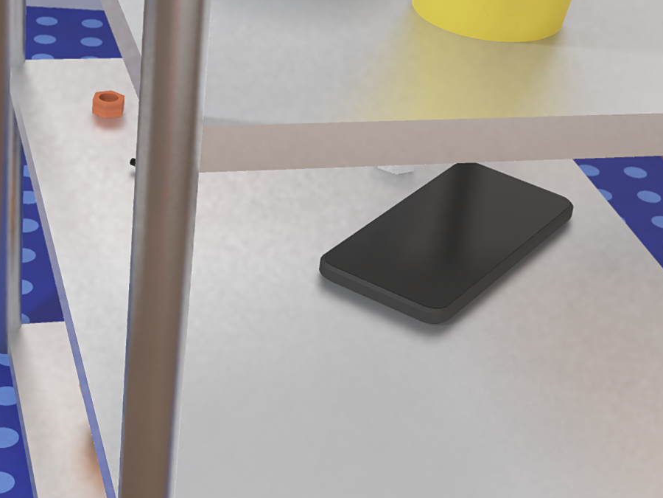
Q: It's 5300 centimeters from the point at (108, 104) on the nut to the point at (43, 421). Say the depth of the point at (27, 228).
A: 114.9 centimeters.
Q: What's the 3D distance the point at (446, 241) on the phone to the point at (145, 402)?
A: 29.9 centimeters.
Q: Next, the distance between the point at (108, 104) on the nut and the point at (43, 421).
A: About 19.6 centimeters, going by the photo. Is 5300 centimeters a typo?
